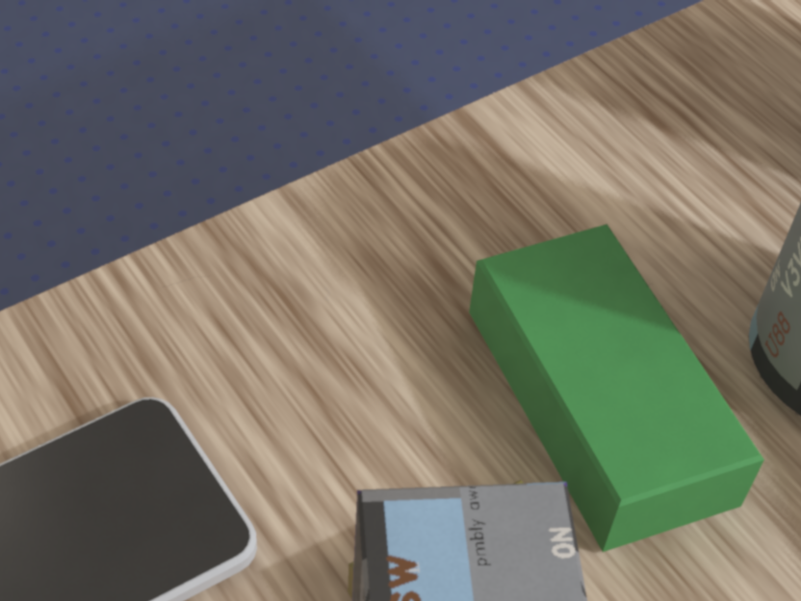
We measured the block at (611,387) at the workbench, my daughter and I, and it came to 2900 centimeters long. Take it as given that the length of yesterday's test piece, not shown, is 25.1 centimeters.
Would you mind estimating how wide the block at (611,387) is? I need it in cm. 5.6 centimeters
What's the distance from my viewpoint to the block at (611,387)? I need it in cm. 42.4 centimeters.
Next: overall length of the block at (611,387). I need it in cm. About 10.8 centimeters, going by the photo. Is 2900 centimeters a typo?
